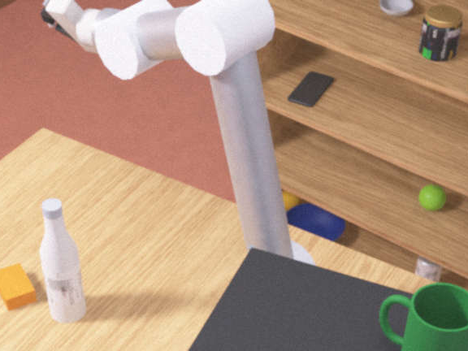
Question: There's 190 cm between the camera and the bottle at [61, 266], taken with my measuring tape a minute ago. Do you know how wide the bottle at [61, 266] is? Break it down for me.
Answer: Depth ~ 190.0 cm (from the question)
Edges: (41, 263), (78, 257)
Apparent span = sqrt((78 - 41)**2 + (263 - 257)**2) = 37 px
Focal length ~ 970 px
True span = depth * apparent span / focal length = 190.0 * 37 / 970 = 7.2 cm
